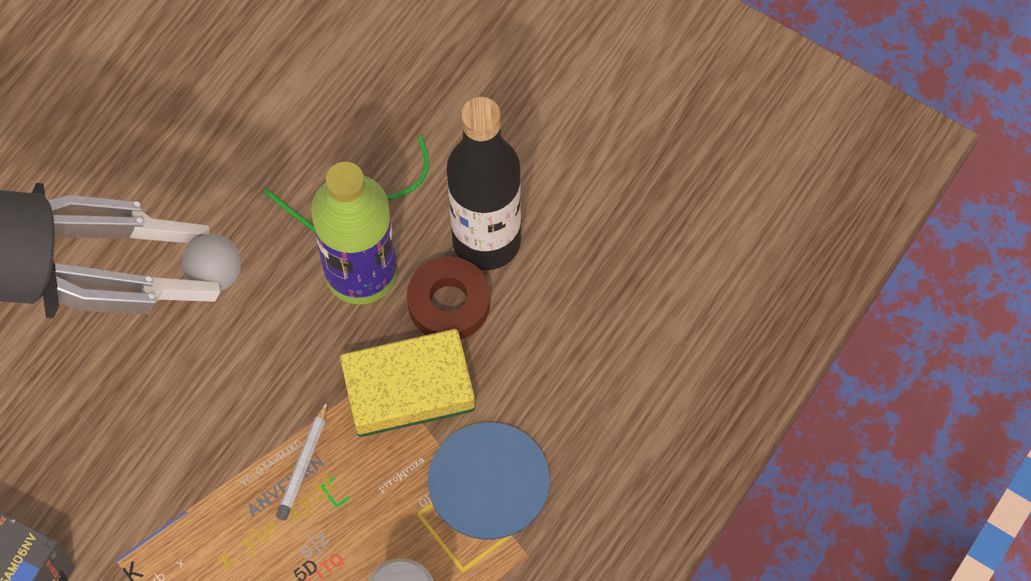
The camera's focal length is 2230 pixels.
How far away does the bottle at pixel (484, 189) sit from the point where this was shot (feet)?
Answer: About 5.9 ft
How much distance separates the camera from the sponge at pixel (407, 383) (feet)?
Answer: About 6.1 ft
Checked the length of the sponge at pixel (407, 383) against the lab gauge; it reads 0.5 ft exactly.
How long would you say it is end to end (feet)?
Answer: 0.5 ft
